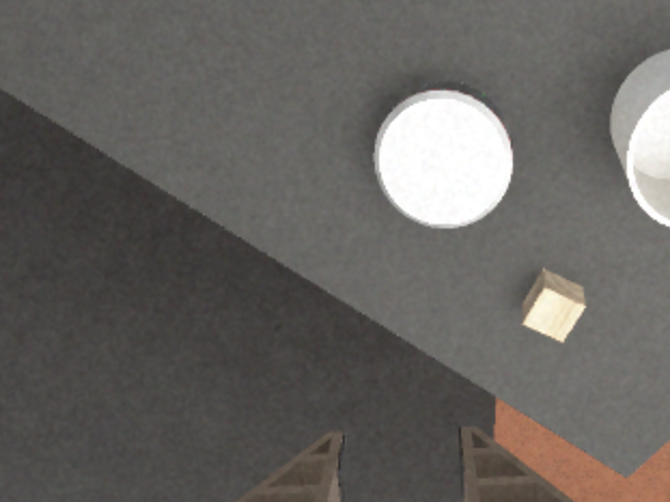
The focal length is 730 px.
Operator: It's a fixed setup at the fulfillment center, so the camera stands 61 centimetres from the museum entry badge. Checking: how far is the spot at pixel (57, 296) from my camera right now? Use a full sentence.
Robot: The z-distance from the camera to the spot at pixel (57, 296) is 73.5 centimetres.
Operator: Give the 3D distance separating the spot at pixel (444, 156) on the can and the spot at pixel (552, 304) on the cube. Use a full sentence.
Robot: The segment joining the spot at pixel (444, 156) on the can and the spot at pixel (552, 304) on the cube has a length of 12.3 centimetres.
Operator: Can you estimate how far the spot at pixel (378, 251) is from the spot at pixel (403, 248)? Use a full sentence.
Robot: Between the spot at pixel (403, 248) and the spot at pixel (378, 251), the distance is 1.9 centimetres.
